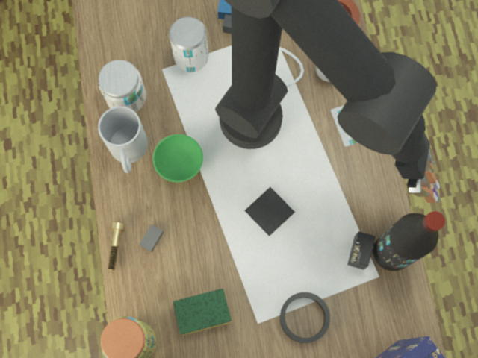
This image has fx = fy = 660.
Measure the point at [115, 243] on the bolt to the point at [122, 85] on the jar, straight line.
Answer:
The straight-line distance between the point at [115, 243] on the bolt and the point at [122, 85] on the jar is 12.2 inches.
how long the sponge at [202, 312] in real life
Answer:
The span of the sponge at [202, 312] along its longest direction is 3.9 inches.
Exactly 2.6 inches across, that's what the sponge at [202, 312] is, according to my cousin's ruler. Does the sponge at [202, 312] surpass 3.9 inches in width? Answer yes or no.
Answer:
no
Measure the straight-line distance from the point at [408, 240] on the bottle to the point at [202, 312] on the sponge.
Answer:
The straight-line distance between the point at [408, 240] on the bottle and the point at [202, 312] on the sponge is 15.9 inches.
